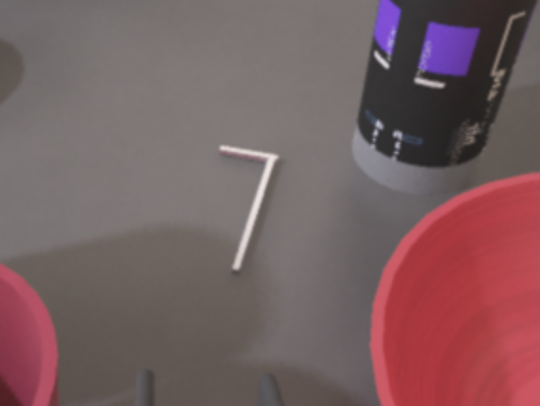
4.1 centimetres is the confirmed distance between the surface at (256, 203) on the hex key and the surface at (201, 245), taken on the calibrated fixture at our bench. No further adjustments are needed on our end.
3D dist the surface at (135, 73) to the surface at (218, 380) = 25.5 centimetres
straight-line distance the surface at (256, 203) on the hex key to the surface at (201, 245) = 4.1 centimetres
